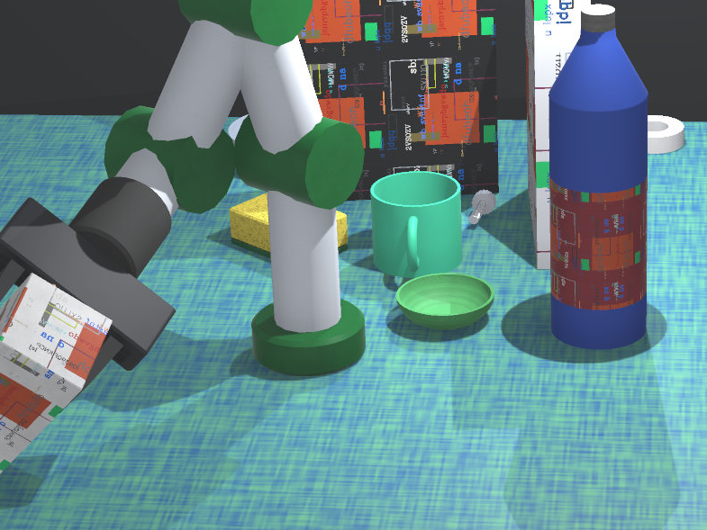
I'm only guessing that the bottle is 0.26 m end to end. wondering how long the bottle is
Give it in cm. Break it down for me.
Distance from the camera ≈ 214.8 cm
Edges: (598, 4), (598, 349)
Span in the image = 349 - 4 = 345 px
Focal length ≈ 2410 px
Real span = distance from the camera × span in the image / focal length = 214.8 × 345 / 2410 = 30.7 cm
